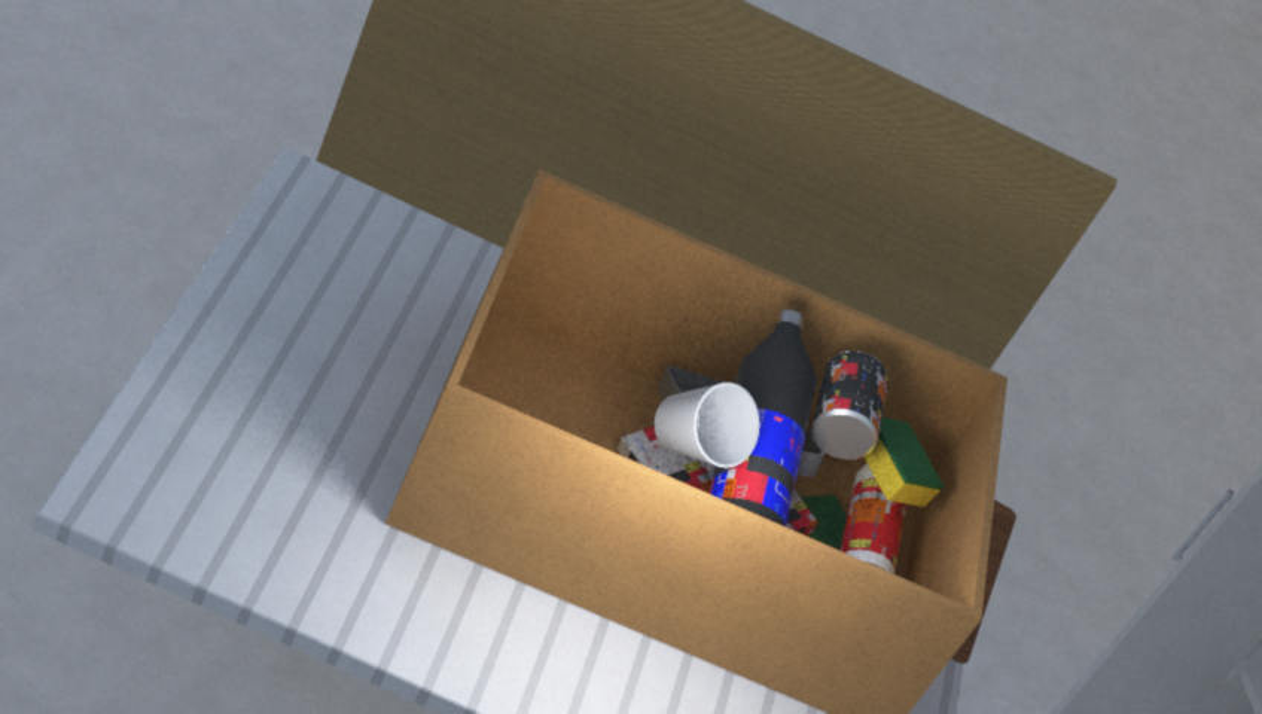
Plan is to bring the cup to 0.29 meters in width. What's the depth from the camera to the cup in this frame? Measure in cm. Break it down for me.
True span ≈ 11.0 cm
Edge pixels: (655, 424), (758, 424)
Apparent span = 758 - 655 = 103 px
Focal length ≈ 2140 px
Distance = focal length * true span / apparent span = 2140 * 11.0 / 103 = 228.5 cm
